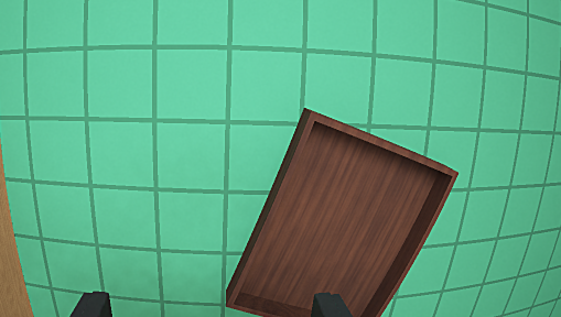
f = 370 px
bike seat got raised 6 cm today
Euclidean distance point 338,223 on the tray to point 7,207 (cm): 131
